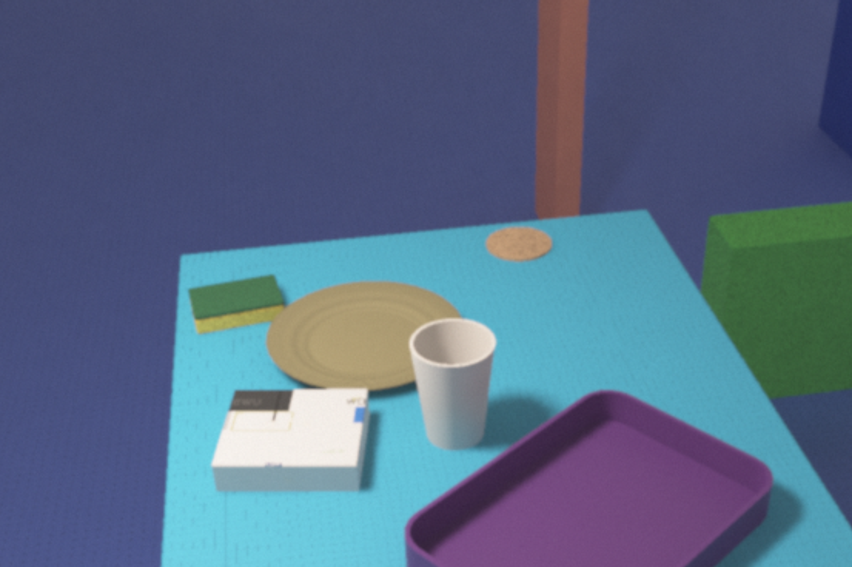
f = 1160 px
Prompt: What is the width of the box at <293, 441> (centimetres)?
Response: roughly 14.4 centimeters

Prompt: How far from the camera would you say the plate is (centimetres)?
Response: roughly 135.6 centimeters

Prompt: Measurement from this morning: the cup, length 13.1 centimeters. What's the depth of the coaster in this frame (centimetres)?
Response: roughly 152.1 centimeters

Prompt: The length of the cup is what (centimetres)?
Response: 13.1 centimeters

